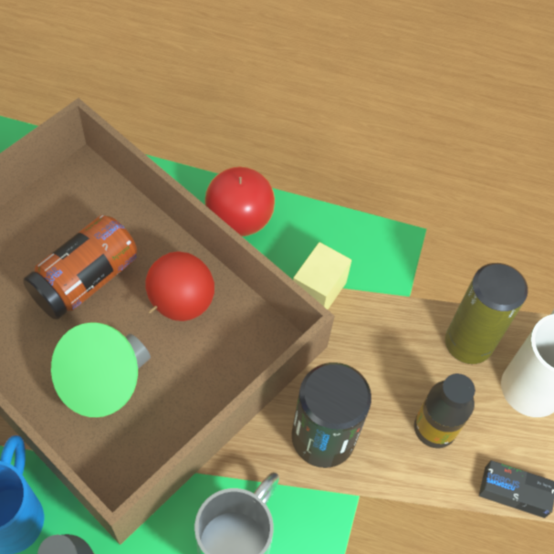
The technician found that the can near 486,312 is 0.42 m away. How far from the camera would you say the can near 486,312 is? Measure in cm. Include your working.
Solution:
Distance from the camera ≈ 42.0 cm (given)
Answer: 42.0 cm
